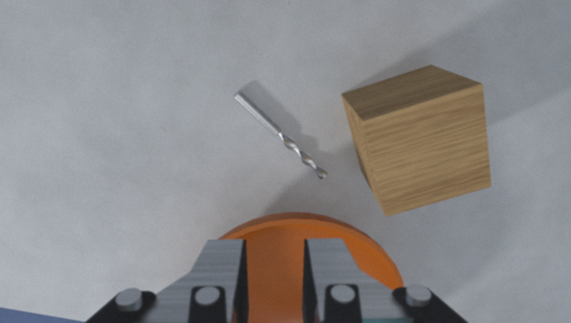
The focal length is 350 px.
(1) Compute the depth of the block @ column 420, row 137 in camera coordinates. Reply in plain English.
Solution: It's about 15.1 centimeters away.
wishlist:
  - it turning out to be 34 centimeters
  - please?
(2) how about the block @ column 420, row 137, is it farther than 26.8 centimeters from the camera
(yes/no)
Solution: no
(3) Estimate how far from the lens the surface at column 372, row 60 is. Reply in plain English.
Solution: The depth is 18.6 centimeters.
